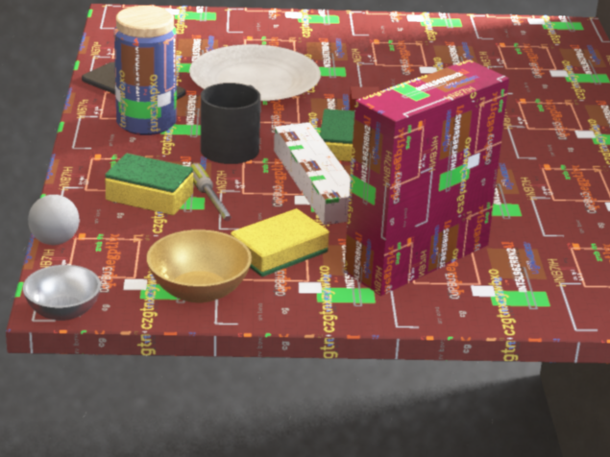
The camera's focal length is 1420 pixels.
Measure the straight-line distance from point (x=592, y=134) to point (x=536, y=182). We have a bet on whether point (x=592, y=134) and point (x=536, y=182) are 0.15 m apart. Roughly 0.17 m.
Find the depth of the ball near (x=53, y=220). Roughly 1.58 m.
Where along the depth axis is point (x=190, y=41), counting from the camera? Roughly 2.11 m.
